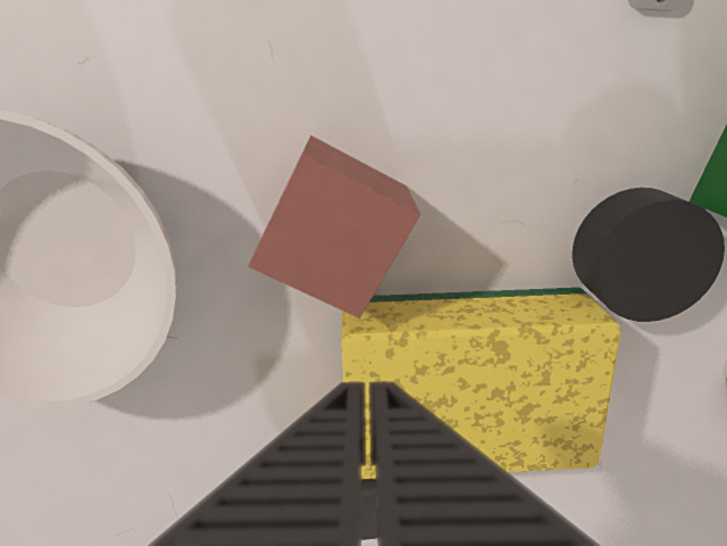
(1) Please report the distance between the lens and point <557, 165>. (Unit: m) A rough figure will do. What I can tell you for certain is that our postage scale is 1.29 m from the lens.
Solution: 0.21 m
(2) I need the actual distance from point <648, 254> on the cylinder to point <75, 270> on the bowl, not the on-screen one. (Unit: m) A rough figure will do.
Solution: 0.23 m
